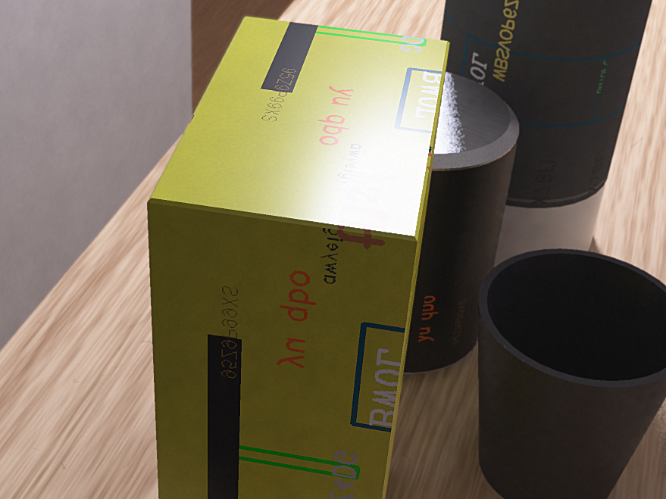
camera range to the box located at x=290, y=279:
25.4 cm
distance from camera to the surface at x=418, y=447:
43.8 cm
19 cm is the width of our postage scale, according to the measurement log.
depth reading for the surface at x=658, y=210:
58.5 cm
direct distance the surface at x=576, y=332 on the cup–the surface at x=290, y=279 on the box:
20.7 cm
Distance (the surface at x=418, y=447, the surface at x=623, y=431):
8.8 cm
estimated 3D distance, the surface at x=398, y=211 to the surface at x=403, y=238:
0.9 cm
